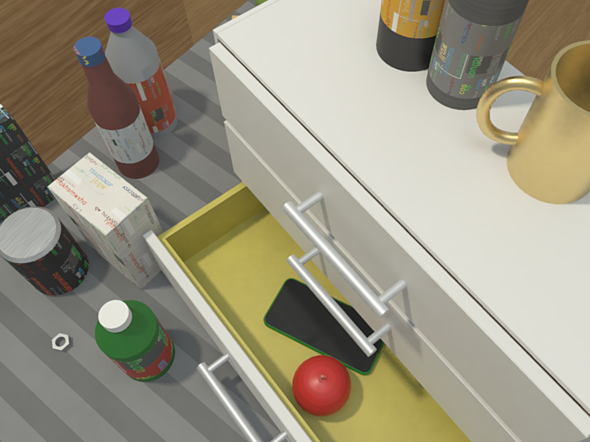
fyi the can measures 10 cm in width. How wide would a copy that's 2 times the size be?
20 cm
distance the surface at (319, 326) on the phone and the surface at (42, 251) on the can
roughly 45.8 cm
